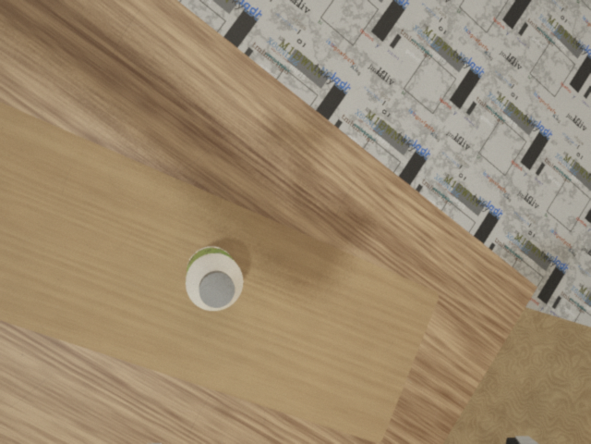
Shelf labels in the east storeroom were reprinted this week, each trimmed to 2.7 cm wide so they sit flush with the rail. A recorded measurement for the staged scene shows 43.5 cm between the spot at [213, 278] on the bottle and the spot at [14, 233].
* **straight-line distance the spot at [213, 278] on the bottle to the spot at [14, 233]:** 43.5 cm
